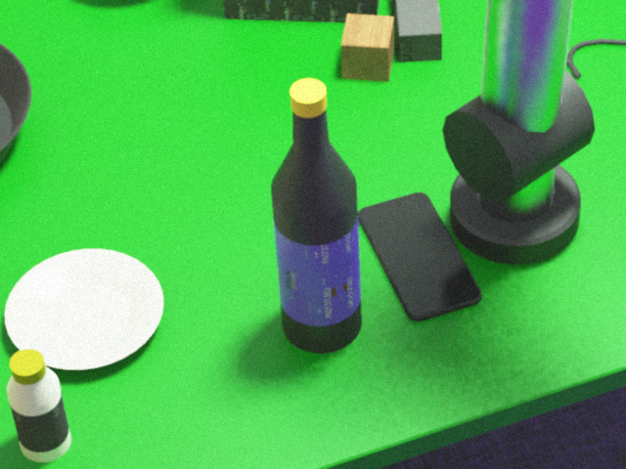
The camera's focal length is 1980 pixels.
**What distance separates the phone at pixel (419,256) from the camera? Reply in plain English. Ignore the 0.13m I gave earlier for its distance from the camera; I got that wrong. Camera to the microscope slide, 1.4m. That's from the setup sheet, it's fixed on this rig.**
The z-distance from the camera to the phone at pixel (419,256) is 1.92m.

